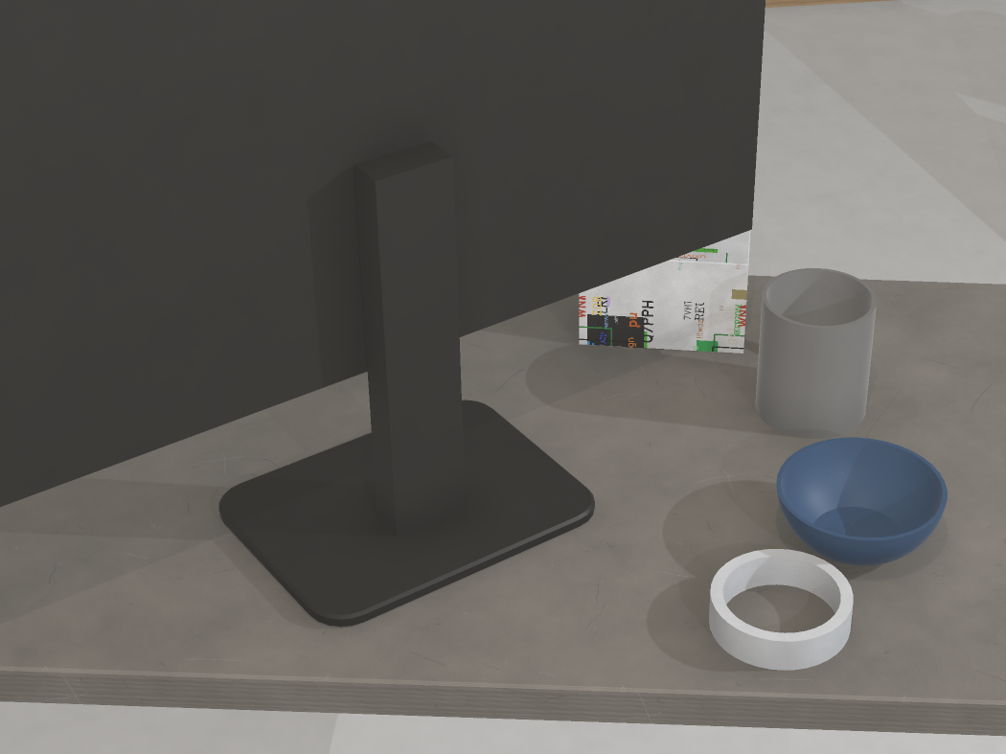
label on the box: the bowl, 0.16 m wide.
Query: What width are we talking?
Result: 0.16 m
